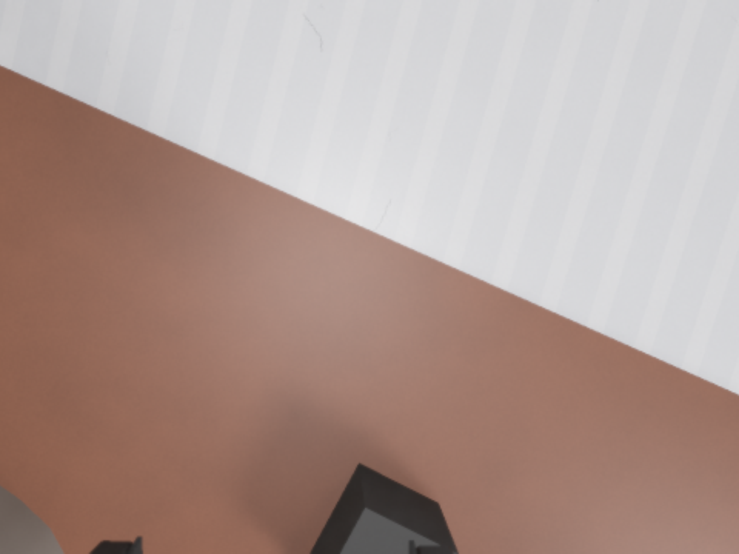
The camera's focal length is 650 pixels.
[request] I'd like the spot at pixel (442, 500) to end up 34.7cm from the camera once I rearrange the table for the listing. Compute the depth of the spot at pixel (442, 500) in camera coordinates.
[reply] ~18.9cm.
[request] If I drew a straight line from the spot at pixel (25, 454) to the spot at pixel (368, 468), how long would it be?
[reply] ~9.8cm.
